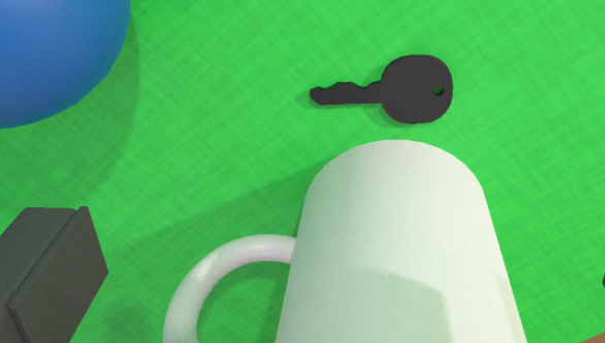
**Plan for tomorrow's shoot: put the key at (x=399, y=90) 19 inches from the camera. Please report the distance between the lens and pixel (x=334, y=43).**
~7.2 inches.

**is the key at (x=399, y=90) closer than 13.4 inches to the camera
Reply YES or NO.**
YES.

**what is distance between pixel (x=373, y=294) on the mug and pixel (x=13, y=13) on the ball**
~4.1 inches.

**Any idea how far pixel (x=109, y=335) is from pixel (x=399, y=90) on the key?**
~7.7 inches.

